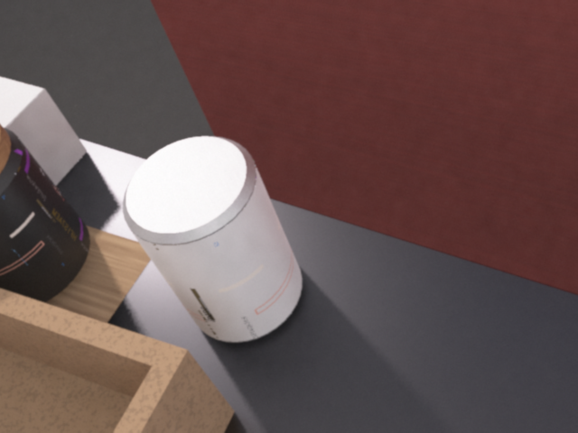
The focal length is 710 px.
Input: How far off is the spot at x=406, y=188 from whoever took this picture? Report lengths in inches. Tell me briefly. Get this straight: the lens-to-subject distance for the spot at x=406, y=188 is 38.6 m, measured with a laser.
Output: That 38.6 m doesn't fit this picture. I'd estimate 38.6 inches.
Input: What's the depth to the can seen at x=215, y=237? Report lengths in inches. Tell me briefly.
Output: It's about 14 inches away.
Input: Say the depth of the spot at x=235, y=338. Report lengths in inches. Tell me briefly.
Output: Approximately 16.8 inches.
